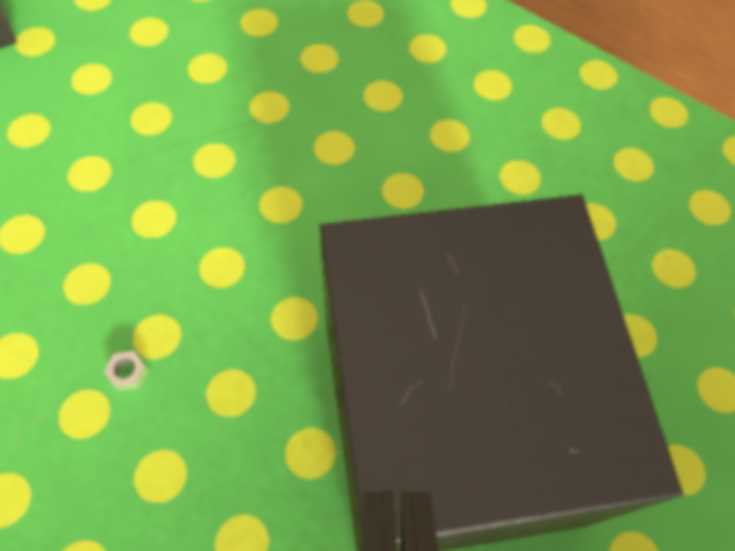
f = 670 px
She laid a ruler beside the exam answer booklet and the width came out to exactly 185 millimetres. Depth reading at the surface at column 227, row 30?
Relative to the camera, the surface at column 227, row 30 sits at a depth of 343 millimetres.
